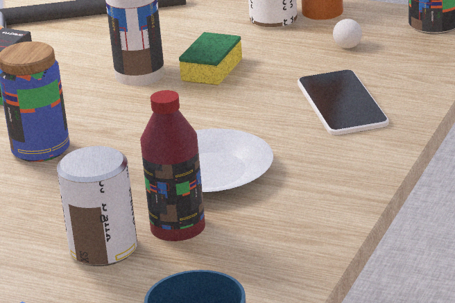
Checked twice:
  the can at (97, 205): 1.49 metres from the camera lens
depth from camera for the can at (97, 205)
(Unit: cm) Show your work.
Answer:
Distance ~ 149.0 cm (as stated)
Answer: 149.0 cm
